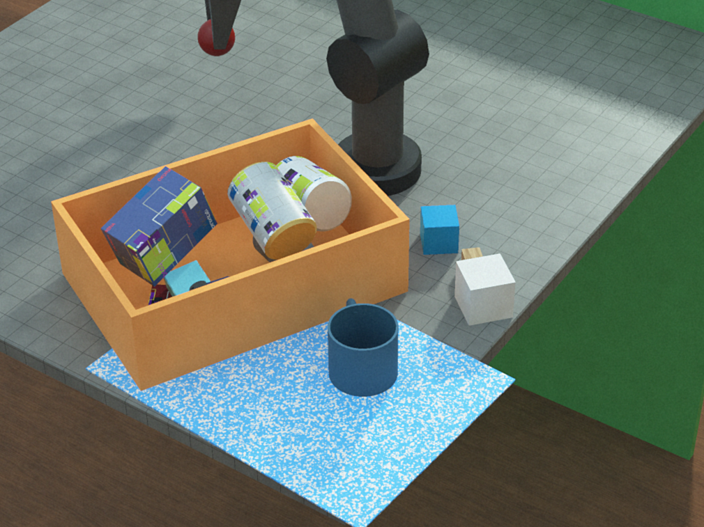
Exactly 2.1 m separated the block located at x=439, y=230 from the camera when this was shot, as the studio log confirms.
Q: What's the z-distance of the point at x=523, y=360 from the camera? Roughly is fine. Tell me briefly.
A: 3.2 m.
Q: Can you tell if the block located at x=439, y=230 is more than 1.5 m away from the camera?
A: yep
